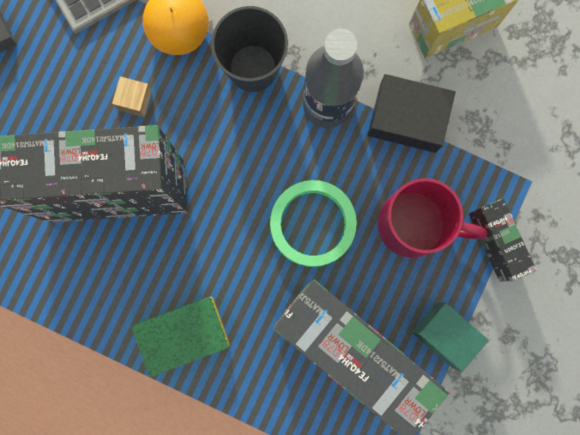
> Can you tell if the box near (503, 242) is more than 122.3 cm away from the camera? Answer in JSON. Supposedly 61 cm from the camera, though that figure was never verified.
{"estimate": false}
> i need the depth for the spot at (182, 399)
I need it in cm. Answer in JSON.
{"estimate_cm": 158}
